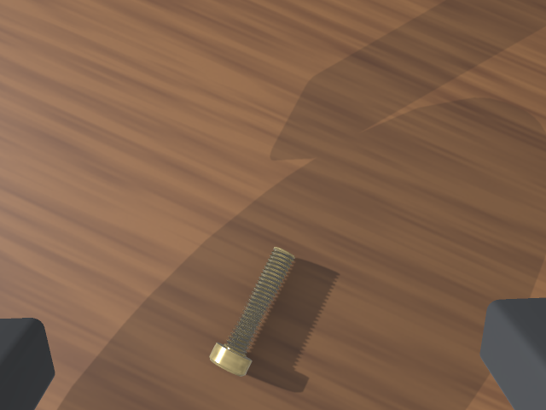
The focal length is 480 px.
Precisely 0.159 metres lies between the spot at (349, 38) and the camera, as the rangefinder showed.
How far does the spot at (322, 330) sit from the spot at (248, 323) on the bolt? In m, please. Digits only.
0.022

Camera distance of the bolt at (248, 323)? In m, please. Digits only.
0.128

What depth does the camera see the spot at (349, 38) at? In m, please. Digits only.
0.159

